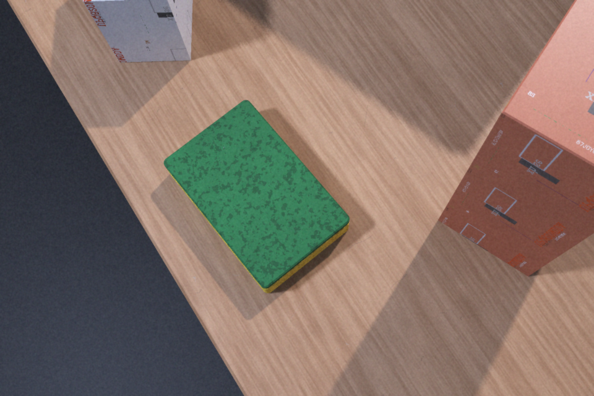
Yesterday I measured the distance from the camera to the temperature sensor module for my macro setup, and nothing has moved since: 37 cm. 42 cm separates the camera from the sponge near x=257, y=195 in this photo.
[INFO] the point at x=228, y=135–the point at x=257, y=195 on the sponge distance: 4.1 cm.
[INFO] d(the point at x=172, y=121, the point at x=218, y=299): 11.8 cm.
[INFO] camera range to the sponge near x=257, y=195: 42 cm.
